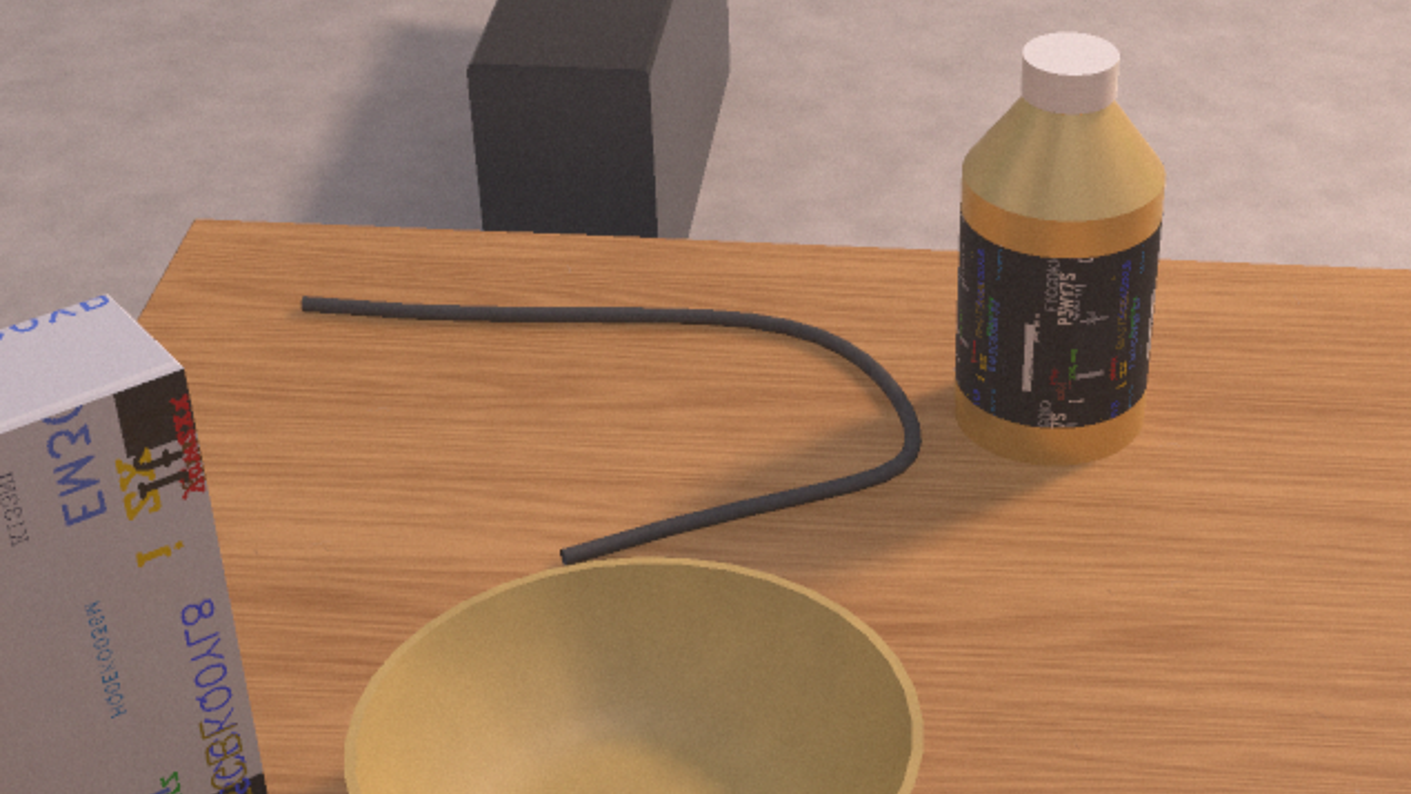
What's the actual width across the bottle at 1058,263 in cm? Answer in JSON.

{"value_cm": 6.3}

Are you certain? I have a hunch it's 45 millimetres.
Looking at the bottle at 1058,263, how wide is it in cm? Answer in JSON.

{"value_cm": 6.3}

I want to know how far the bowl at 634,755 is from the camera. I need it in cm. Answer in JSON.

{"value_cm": 70}

